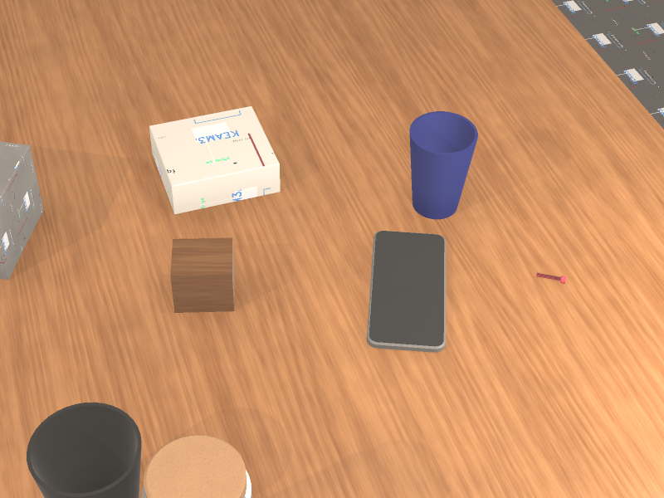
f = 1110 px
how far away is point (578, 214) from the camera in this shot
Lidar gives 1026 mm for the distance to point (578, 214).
1026 mm

